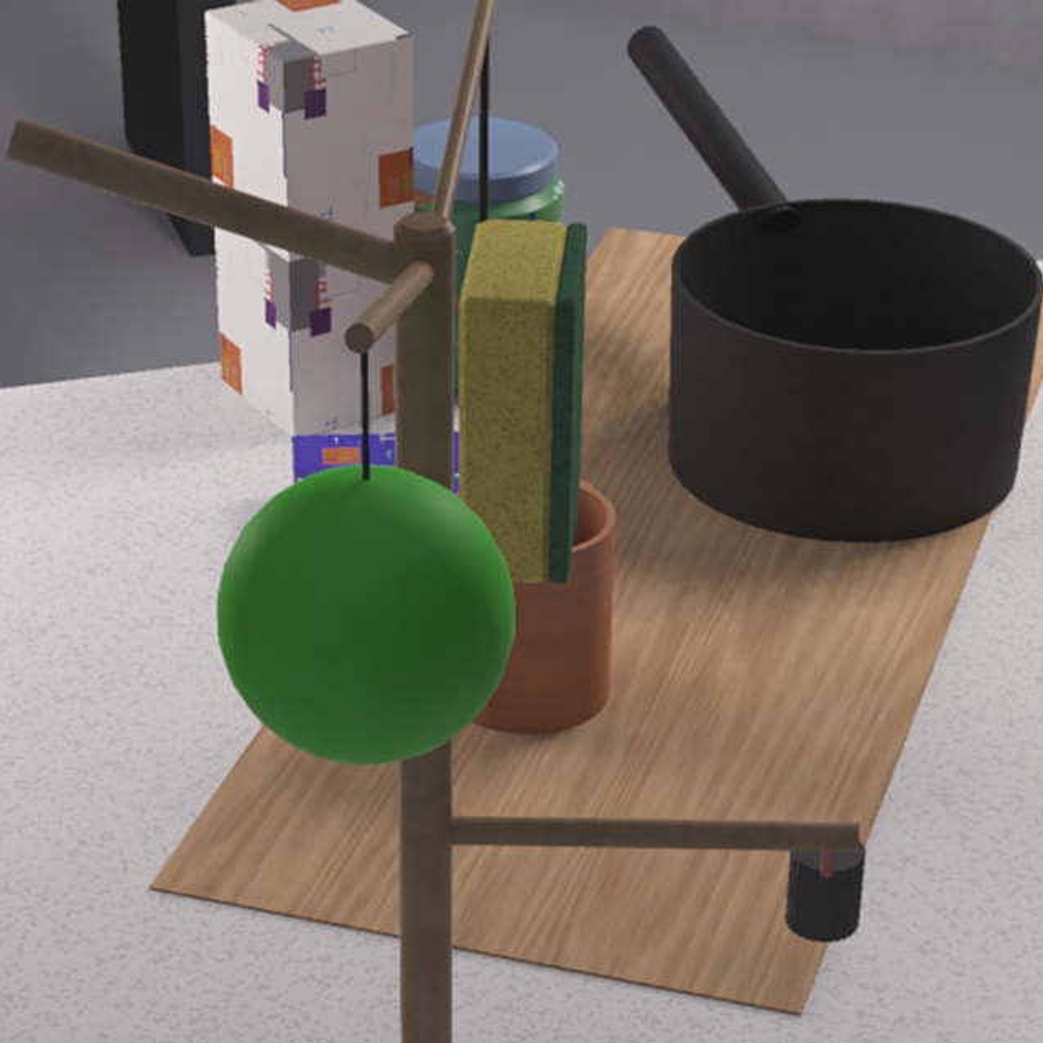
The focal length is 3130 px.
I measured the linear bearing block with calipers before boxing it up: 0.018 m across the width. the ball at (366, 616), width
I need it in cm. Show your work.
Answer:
Depth ≈ 68.7 cm
Edges: (217, 615), (514, 615)
Span in pixels = 514 − 217 = 297 px
Real span = depth × span in pixels ÷ focal length = 68.7 × 297 ÷ 3130 = 6.5 cm
